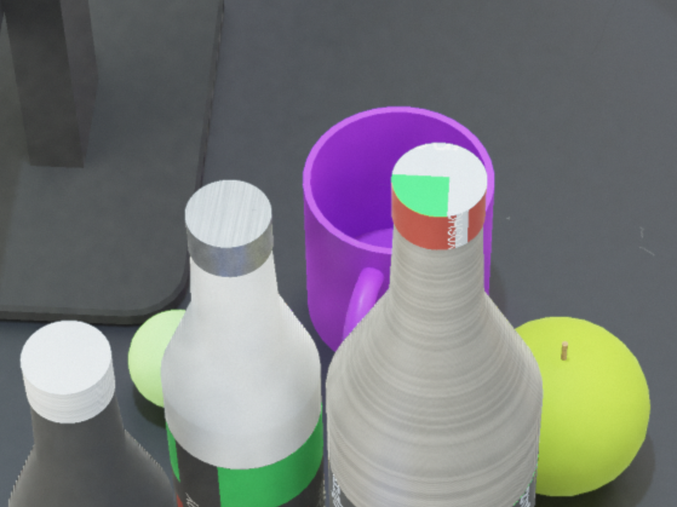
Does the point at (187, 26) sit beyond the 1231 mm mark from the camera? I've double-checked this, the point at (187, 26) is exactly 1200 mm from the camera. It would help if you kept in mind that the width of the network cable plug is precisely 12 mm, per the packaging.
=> nope
